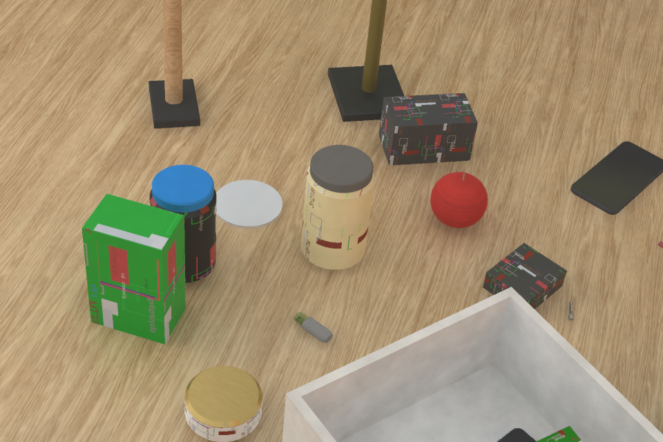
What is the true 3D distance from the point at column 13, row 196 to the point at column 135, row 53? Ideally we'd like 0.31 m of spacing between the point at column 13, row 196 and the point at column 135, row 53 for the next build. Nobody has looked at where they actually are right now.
0.36 m
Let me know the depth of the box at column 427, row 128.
1.58 m
